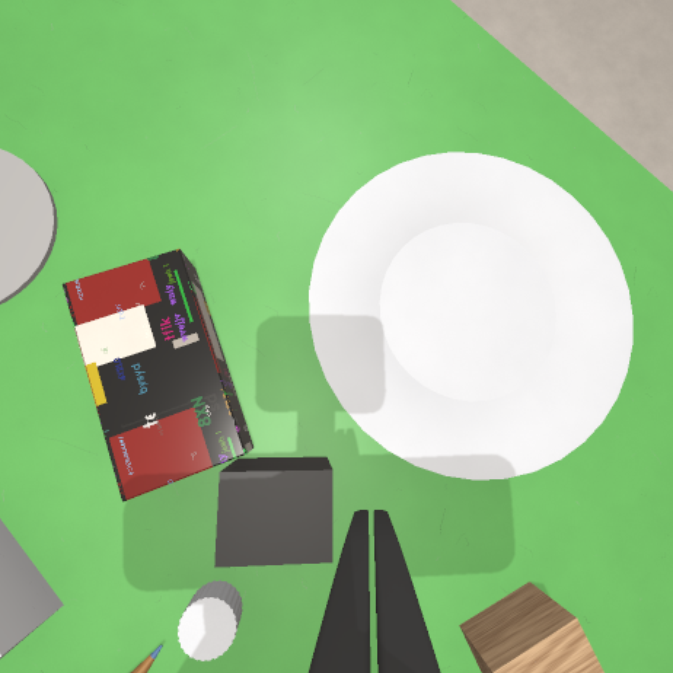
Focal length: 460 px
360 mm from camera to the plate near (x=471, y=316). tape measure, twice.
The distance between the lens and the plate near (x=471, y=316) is 360 mm.
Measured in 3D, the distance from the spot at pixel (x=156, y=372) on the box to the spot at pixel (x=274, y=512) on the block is 113 mm.
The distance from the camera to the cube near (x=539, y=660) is 275 mm.
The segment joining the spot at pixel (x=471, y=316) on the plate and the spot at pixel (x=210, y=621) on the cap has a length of 270 mm.
